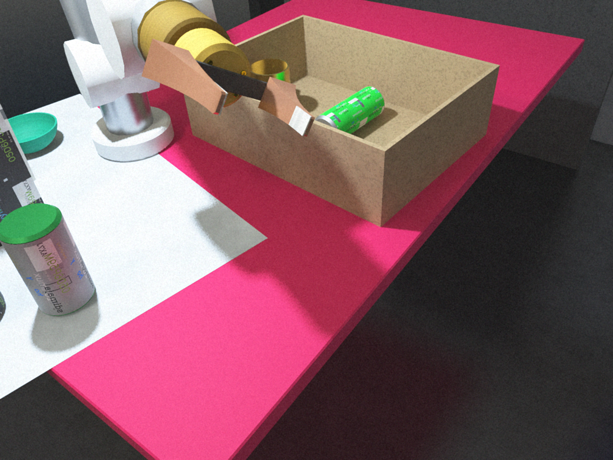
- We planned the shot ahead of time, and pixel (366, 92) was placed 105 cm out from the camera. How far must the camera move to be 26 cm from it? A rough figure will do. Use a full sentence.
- Going by the figure you gave, it's 79 cm.
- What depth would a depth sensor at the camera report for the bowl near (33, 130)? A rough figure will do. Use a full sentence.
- The bowl near (33, 130) sits 111 cm from the camera.
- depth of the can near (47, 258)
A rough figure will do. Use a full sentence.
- Measured from the camera, the can near (47, 258) is 66 cm away.
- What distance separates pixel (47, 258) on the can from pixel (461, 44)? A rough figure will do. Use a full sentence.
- The segment joining pixel (47, 258) on the can and pixel (461, 44) has a length of 115 cm.
